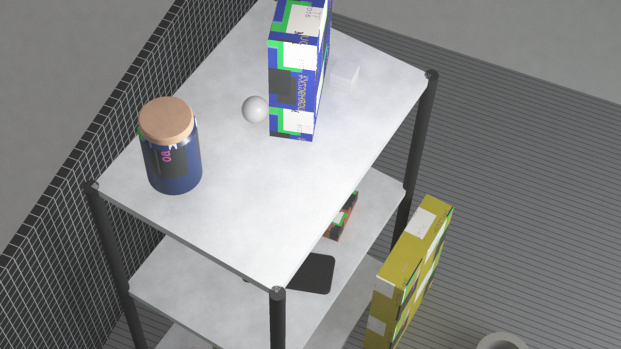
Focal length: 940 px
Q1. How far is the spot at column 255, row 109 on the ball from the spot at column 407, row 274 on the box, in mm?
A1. The distance is about 447 mm.

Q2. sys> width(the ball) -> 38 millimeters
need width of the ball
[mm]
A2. You said it's 38 mm.

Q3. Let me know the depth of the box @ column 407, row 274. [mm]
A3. It's 1583 mm away.

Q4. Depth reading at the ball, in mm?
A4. Depth: 1312 mm.

